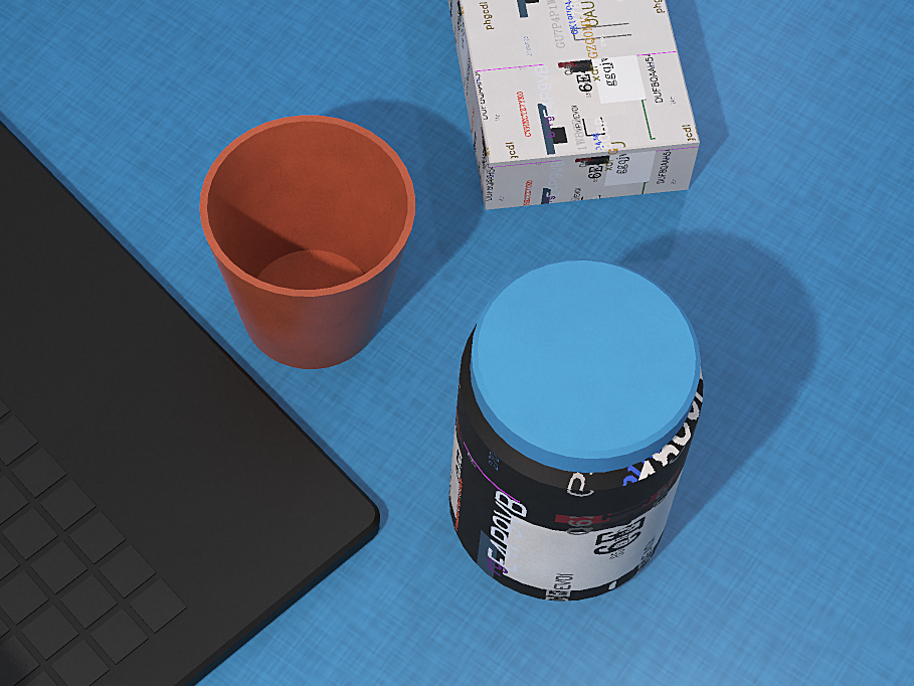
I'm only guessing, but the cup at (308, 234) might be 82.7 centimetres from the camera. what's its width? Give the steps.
Depth ≈ 80.1 cm
Edge pixels: (223, 278), (414, 194)
Apparent span = √((414 − 223)² + (278 − 194)²) = 209 px
Focal length ≈ 2060 px
Real span = depth × apparent span / focal length = 80.1 × 209 / 2060 = 8.1 cm
